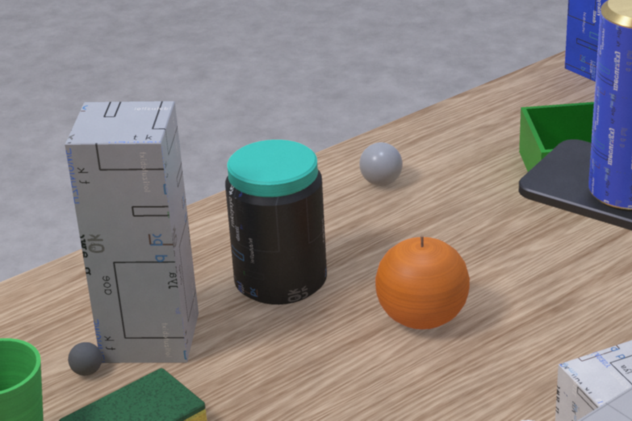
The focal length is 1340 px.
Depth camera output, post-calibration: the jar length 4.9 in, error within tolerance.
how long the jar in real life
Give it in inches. 4.9 in
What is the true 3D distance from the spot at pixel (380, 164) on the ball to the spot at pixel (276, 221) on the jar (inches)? About 7.5 in
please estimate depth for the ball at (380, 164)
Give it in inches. About 45 in
